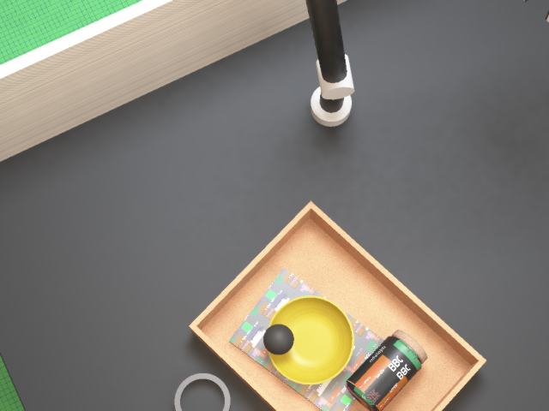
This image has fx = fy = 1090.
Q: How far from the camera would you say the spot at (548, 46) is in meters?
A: 2.04 m
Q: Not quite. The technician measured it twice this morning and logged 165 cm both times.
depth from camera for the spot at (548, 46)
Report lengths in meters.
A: 1.65 m
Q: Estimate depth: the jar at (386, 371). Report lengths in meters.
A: 1.46 m
